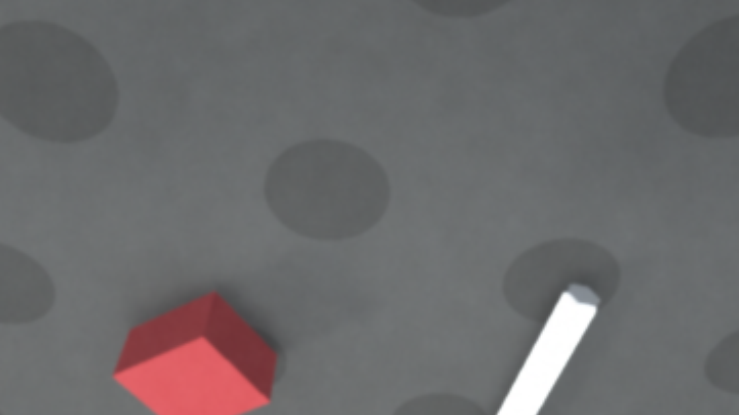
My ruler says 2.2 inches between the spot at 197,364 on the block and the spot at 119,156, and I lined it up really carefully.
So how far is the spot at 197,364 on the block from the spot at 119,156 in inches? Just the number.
2.2
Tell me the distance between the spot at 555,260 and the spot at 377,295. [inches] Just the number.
1.8
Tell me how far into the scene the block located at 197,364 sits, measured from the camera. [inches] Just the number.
7.3
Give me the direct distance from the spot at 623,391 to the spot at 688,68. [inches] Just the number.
4
